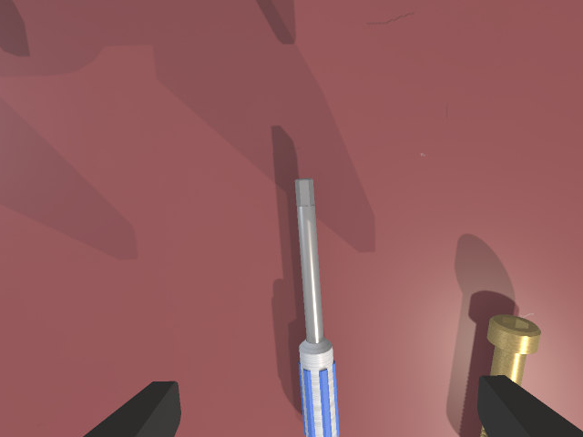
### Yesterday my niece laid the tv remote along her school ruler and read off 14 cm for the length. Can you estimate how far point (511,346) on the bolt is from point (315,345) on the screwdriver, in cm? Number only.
7.4

